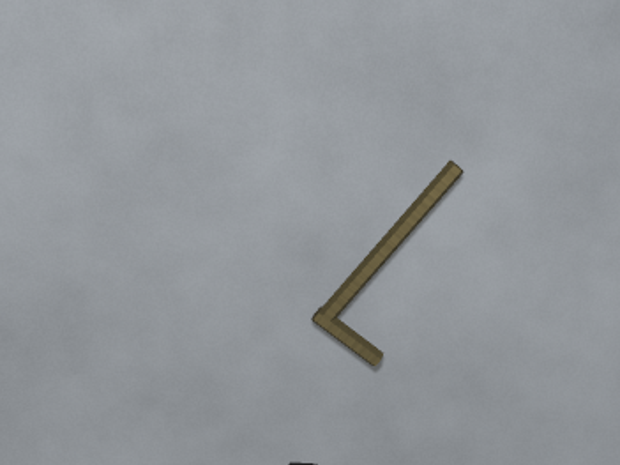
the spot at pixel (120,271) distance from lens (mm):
264
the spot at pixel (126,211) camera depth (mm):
258
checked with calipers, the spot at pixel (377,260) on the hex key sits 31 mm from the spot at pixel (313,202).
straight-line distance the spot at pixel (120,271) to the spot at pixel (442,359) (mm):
123
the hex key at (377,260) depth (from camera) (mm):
275
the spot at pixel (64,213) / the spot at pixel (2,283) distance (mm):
35
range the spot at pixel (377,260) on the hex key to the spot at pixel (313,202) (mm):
31
